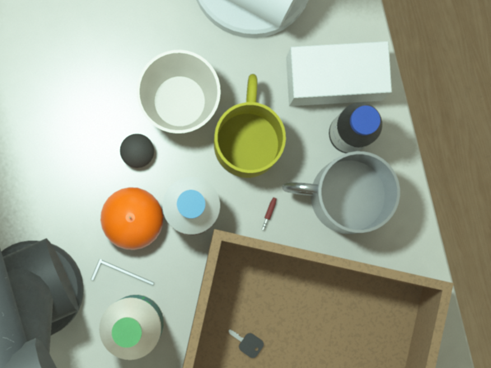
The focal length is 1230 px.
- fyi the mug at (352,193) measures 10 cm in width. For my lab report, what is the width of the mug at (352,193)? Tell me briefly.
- The width across the mug at (352,193) works out to 10 cm.
